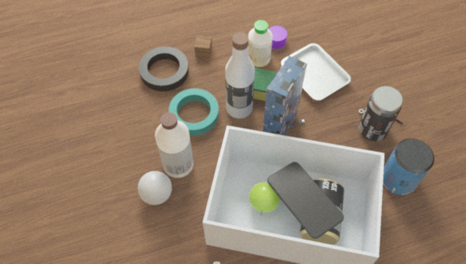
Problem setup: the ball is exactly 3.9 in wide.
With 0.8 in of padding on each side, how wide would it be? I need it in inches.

5.5 in

